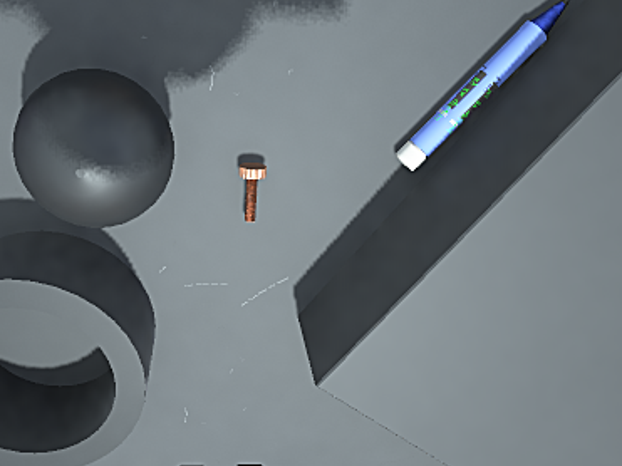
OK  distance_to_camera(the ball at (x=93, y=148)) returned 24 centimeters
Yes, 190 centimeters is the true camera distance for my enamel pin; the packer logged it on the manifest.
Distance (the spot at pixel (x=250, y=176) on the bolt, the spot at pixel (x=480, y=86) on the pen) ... 13.1 centimeters.
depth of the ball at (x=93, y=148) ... 24 centimeters.
